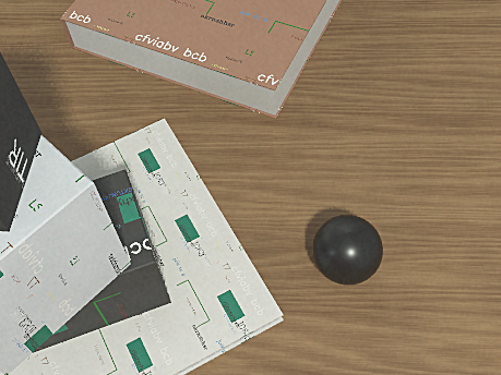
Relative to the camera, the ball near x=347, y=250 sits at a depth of 0.38 meters.
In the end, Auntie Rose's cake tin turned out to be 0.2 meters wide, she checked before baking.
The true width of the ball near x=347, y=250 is 0.04 meters.
